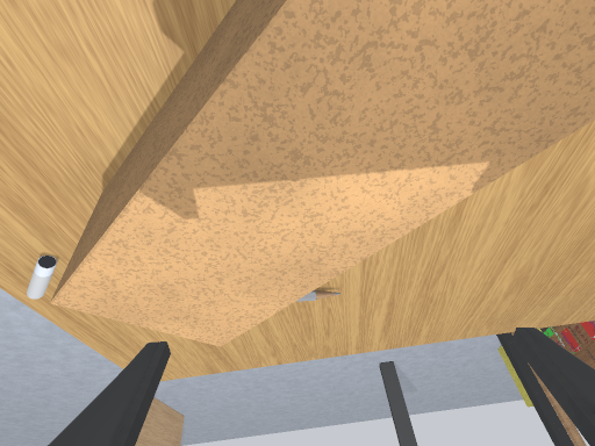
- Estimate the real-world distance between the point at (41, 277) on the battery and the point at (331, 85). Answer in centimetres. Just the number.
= 23.6
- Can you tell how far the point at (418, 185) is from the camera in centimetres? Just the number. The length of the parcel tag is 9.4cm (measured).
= 10.5
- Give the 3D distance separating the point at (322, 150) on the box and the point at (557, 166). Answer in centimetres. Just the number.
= 18.9
